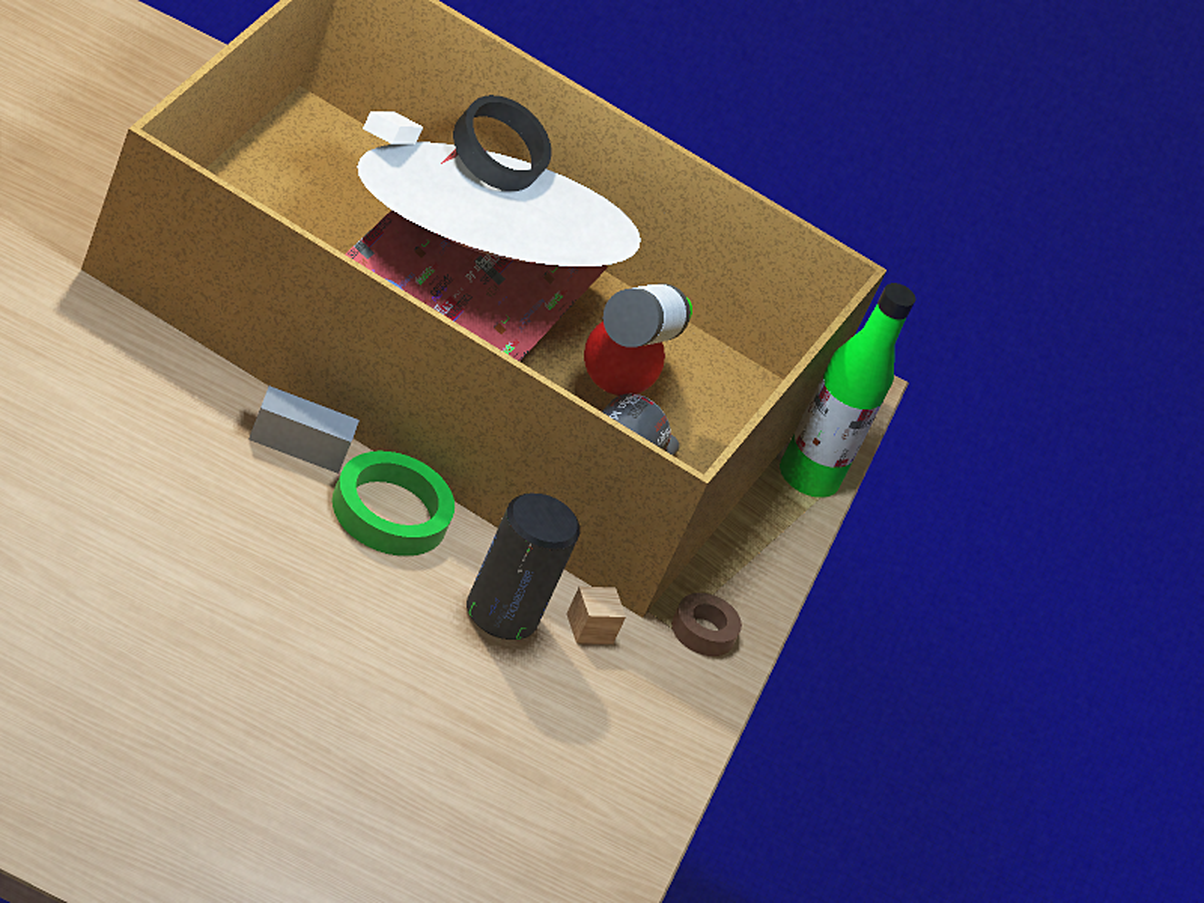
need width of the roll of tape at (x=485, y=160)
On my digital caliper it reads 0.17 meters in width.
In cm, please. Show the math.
Physical size = 17.0 cm, as given
No estimate is needed, so the answer is 17.0 cm.
